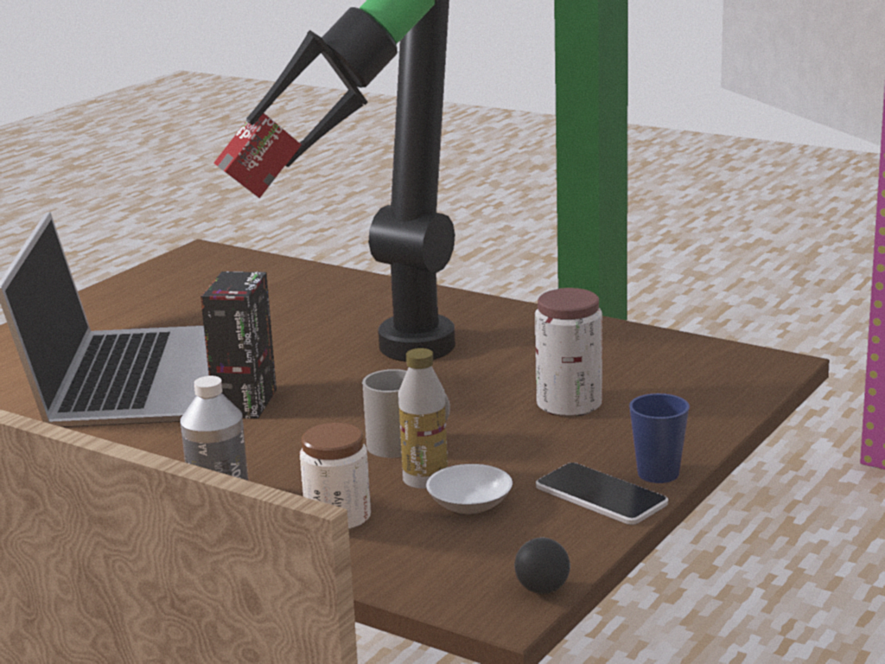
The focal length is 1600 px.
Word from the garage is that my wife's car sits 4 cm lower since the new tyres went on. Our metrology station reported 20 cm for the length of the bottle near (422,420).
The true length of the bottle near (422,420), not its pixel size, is 20 cm.
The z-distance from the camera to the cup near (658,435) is 220 cm.
